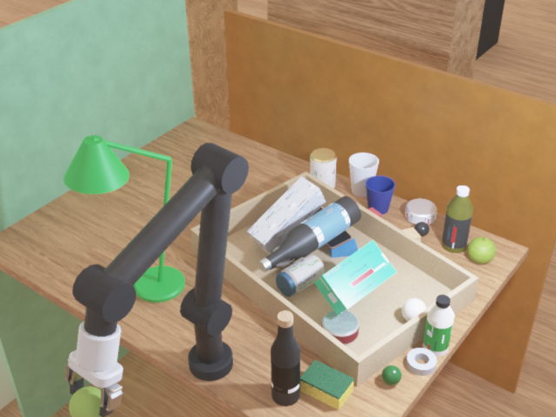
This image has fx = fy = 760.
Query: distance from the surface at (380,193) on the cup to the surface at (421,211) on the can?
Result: 0.12 meters.
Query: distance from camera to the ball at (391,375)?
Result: 1.6 meters.
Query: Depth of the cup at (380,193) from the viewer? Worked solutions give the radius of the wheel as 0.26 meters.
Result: 2.06 meters.
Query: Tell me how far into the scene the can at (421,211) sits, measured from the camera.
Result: 2.07 meters.
